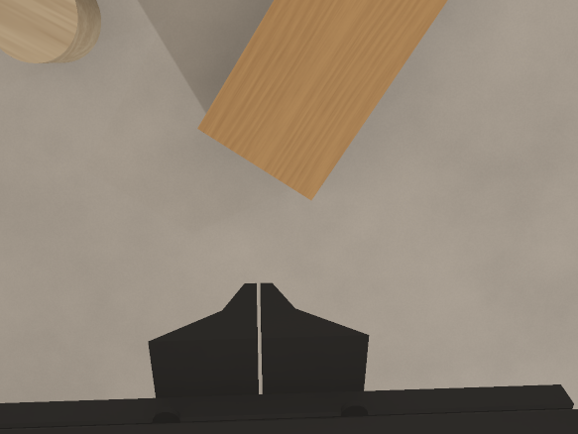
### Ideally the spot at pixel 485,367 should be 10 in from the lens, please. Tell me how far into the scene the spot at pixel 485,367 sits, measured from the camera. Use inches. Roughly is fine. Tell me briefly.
11 in, roughly.

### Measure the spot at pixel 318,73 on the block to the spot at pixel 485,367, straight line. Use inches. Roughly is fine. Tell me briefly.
Straight line: 7 in.

